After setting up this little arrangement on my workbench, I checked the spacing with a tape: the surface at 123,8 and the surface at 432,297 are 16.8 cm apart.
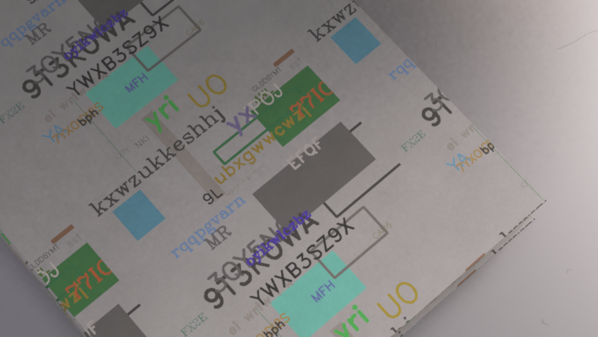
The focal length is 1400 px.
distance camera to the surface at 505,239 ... 55.6 cm
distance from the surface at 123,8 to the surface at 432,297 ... 16.8 cm
